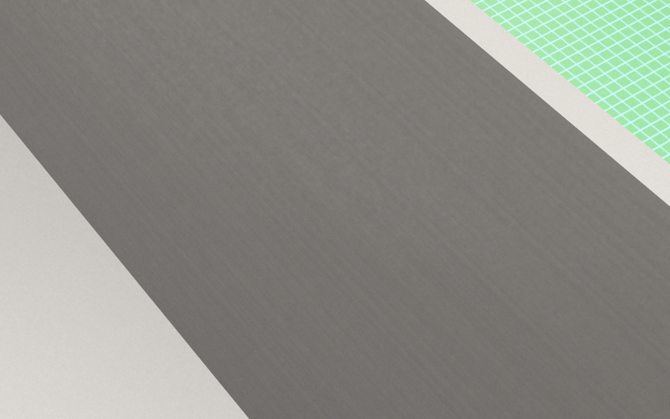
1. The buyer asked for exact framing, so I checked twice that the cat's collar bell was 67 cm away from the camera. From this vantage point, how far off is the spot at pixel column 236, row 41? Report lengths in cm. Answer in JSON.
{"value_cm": 34.8}
